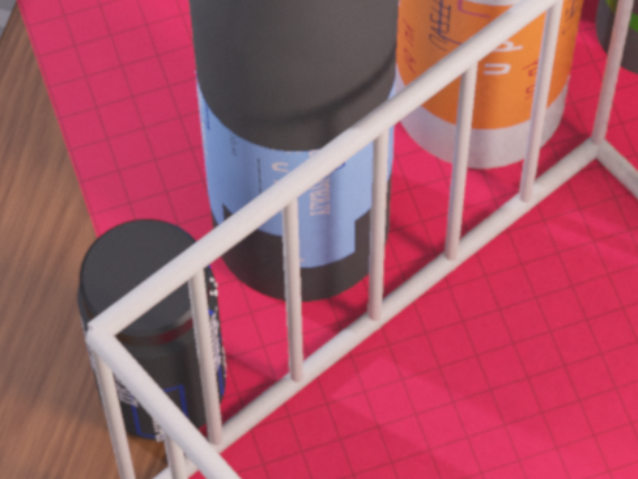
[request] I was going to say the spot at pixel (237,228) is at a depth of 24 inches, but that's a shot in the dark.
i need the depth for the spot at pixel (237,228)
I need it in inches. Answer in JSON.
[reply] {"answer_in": 38}
